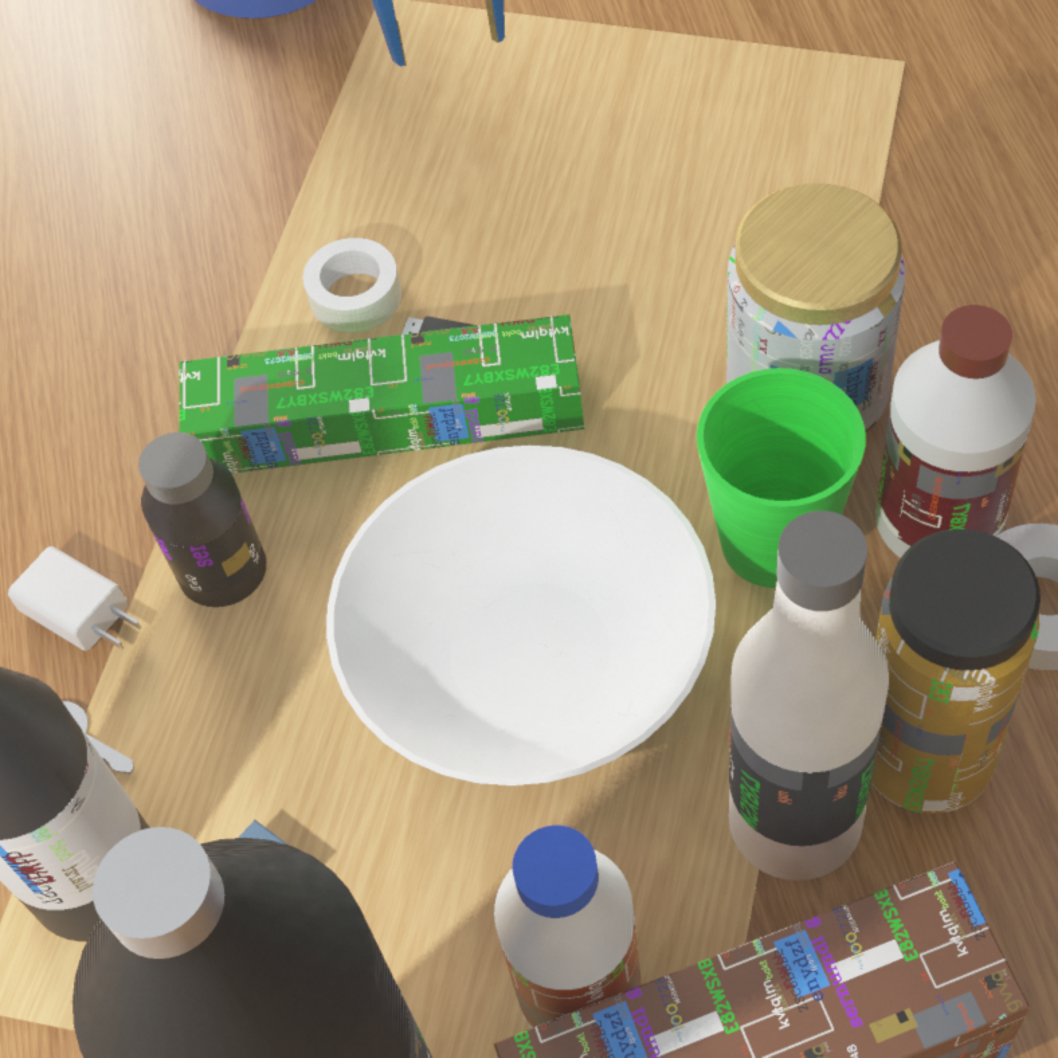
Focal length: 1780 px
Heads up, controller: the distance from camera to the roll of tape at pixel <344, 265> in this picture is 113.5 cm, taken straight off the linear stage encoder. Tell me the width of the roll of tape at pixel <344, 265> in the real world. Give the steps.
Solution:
Distance from the camera: about 113.5 cm, as given
Opposite edges: (308, 298), (396, 272)
Size in the image = sqrt((396 - 308)^2 + (298 - 272)^2) = 92 px
Physical size = distance from the camera * size in the image / focal length = 113.5 * 92 / 1780 = 5.9 cm
